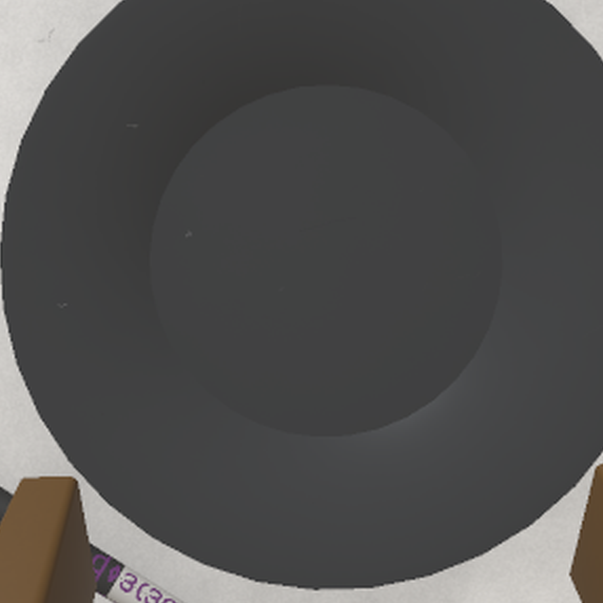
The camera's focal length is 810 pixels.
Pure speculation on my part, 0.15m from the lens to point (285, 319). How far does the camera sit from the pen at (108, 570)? 0.19m.
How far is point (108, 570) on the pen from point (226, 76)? 0.119m.
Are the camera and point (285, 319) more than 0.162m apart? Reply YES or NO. YES.
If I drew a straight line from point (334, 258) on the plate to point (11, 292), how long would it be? 0.075m.
